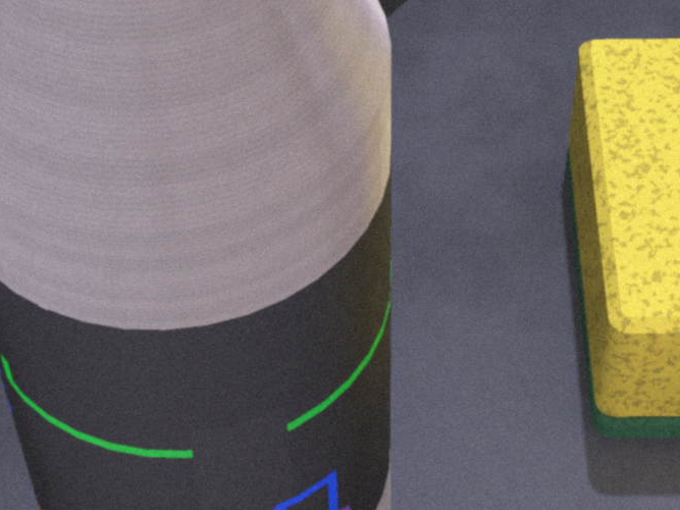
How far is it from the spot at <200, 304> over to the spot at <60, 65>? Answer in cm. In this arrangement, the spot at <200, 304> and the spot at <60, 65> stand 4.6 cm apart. 4.6 cm
